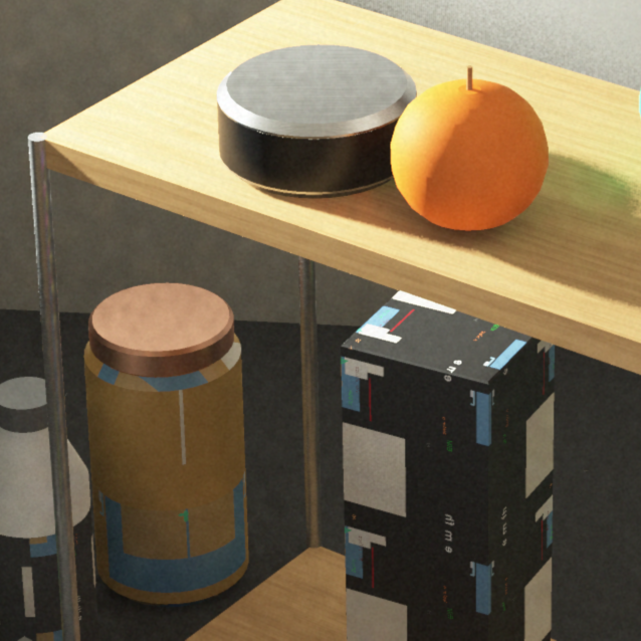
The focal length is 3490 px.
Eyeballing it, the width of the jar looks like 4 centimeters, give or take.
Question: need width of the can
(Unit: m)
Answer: Approximately 0.08 m.

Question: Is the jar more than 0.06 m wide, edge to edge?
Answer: Yes.

